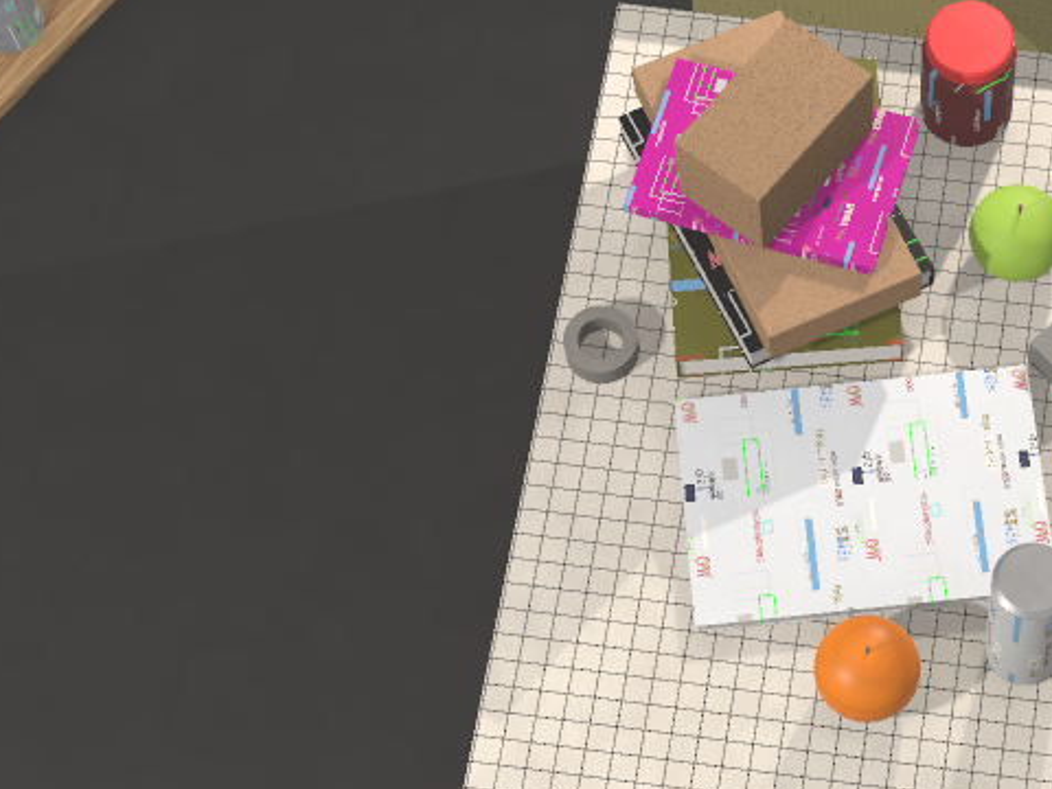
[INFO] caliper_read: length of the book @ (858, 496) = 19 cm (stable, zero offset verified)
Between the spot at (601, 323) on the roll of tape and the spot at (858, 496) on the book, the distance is 17 cm.
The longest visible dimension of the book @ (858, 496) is 19 cm.
